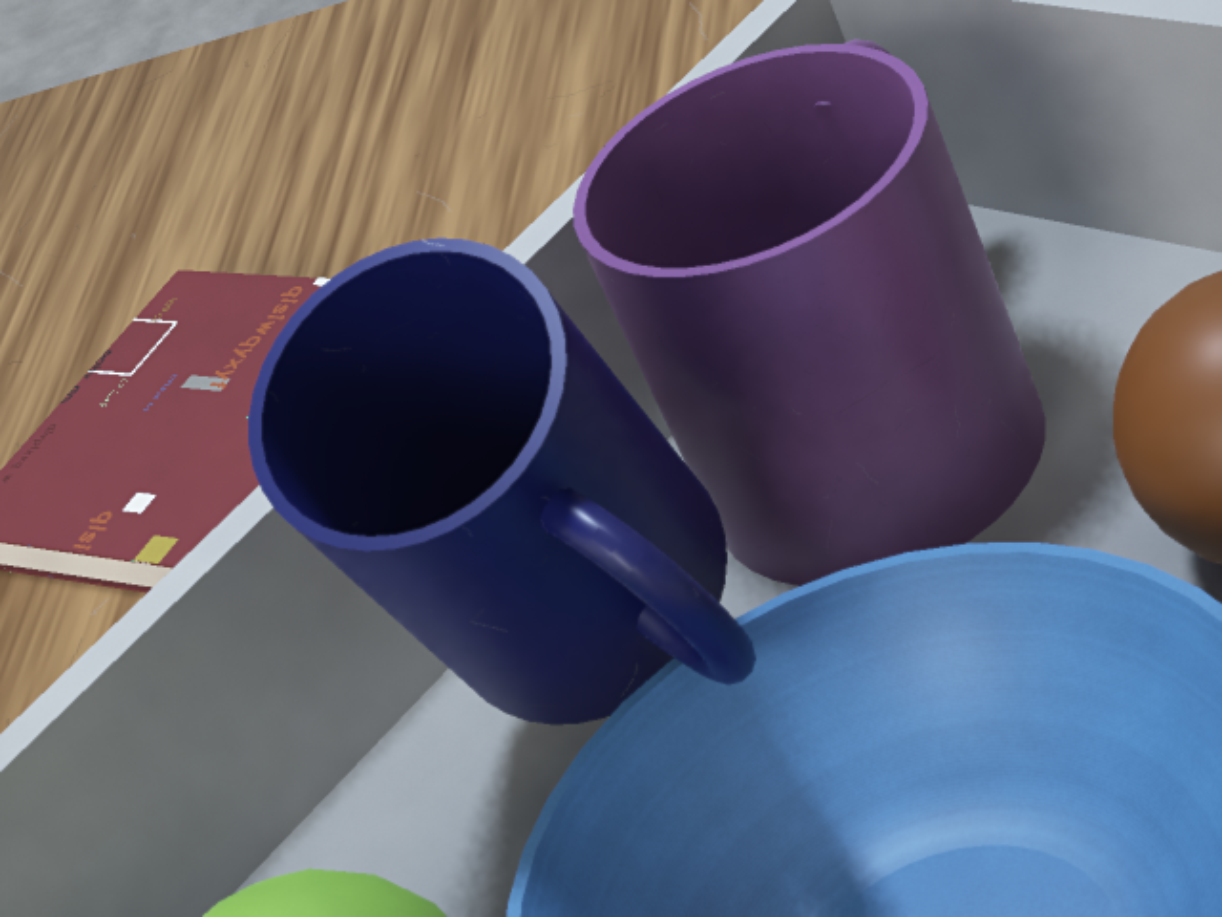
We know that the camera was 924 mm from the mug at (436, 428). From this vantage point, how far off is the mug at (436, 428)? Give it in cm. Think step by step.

Depth ≈ 92.4 cm, as given
Answer: 92.4 cm
